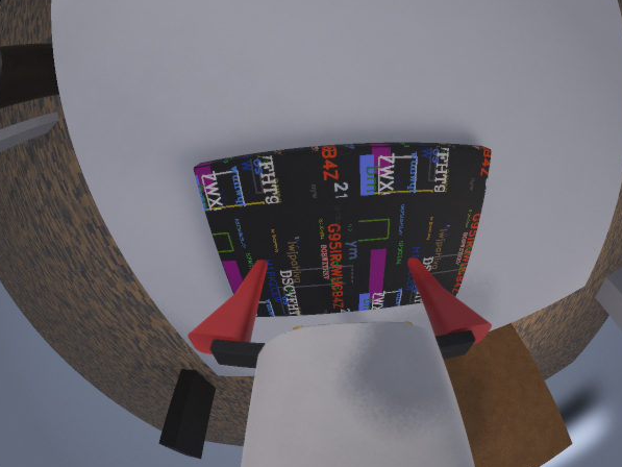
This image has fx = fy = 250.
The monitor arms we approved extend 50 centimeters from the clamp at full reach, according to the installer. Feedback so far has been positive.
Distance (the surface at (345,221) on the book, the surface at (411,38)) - 14.2 centimeters.
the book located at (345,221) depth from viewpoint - 17.7 centimeters.
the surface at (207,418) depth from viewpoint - 146.9 centimeters.
